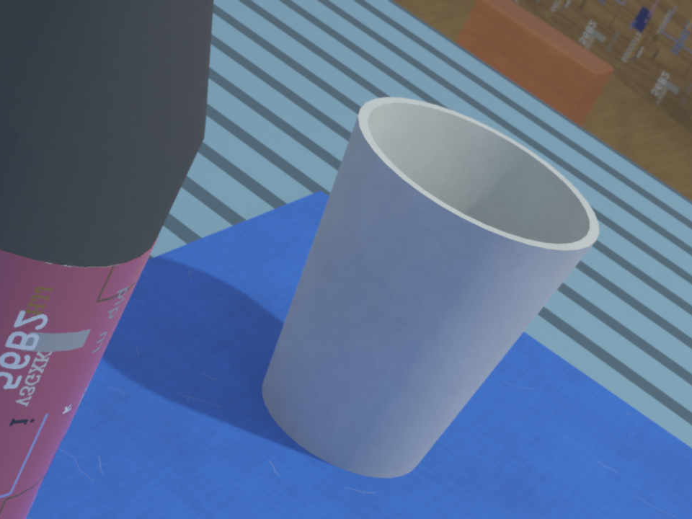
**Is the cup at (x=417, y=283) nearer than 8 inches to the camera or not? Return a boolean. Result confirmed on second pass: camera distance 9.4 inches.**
false

